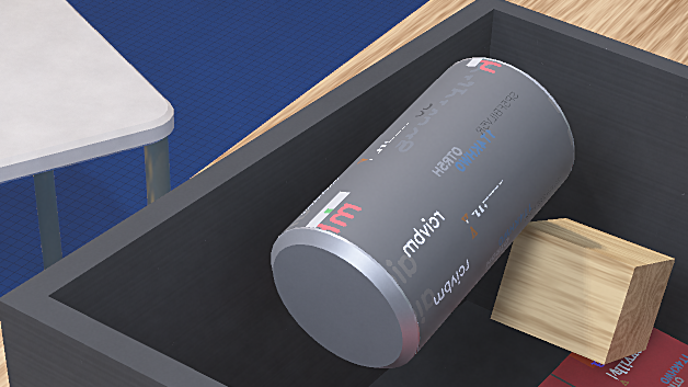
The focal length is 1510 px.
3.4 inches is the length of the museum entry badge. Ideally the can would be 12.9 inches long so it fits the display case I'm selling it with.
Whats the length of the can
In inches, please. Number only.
5.2
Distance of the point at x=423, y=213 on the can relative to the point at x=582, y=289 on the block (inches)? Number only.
3.7
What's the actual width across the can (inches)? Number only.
2.5
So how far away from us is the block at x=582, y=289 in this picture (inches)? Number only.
24.1
